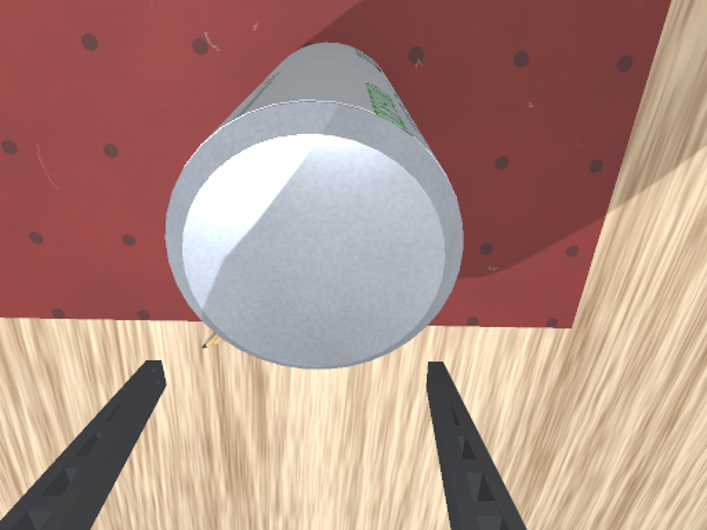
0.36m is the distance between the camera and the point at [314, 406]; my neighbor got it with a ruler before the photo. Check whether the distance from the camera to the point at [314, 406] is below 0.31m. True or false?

False

